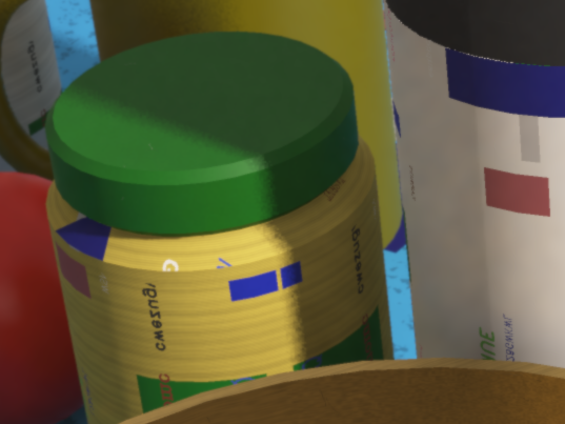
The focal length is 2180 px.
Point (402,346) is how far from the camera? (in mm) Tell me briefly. Measured from the camera, point (402,346) is 562 millimetres away.
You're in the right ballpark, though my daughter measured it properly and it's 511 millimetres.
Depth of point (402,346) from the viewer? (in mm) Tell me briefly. Relative to the camera, point (402,346) sits at a depth of 511 millimetres.
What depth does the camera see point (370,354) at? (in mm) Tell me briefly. Relative to the camera, point (370,354) sits at a depth of 417 millimetres.
